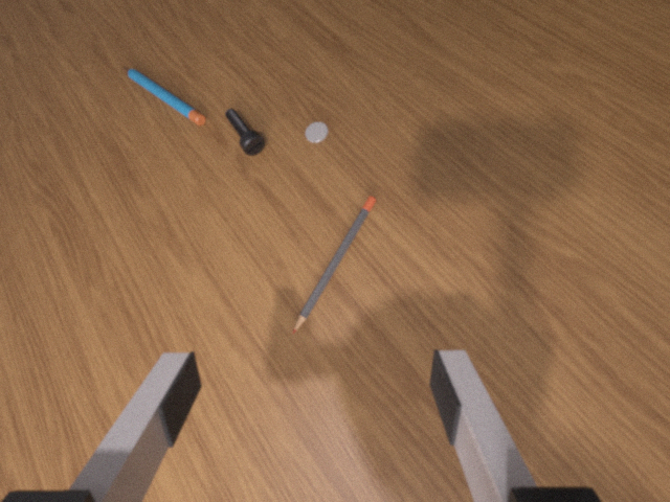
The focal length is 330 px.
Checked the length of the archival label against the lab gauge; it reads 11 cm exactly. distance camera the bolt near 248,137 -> 30.8 cm
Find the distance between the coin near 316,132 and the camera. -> 32 cm
